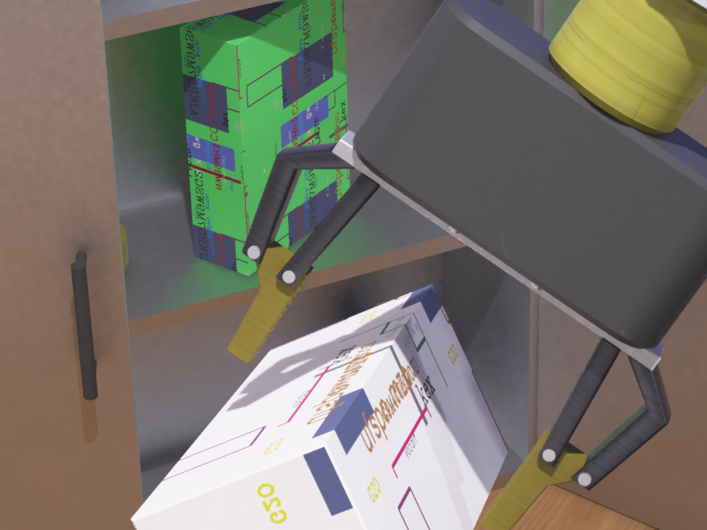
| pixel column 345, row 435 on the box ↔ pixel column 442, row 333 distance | 0.16 m |
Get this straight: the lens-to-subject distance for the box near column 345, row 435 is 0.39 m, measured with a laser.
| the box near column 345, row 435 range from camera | 0.39 m |
